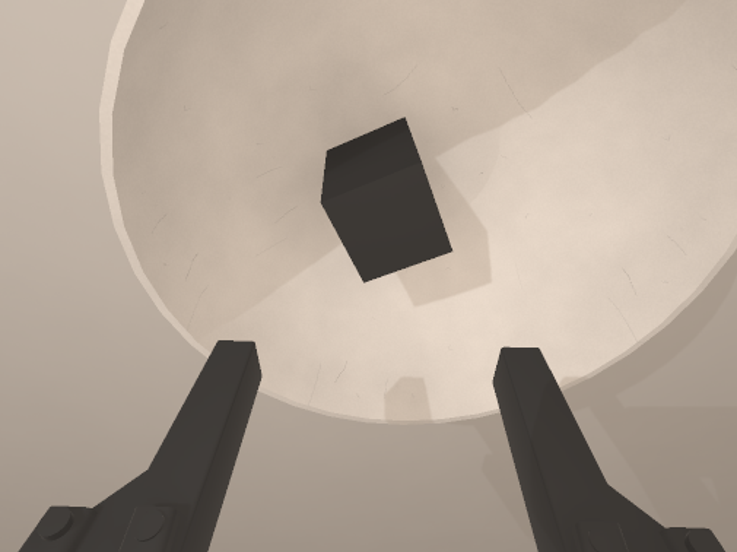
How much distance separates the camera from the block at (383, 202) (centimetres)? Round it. 15 cm
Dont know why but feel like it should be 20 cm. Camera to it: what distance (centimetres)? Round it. 15 cm
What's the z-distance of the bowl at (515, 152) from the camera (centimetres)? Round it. 19 cm
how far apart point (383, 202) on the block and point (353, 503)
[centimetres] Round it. 35 cm
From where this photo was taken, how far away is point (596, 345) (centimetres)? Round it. 18 cm
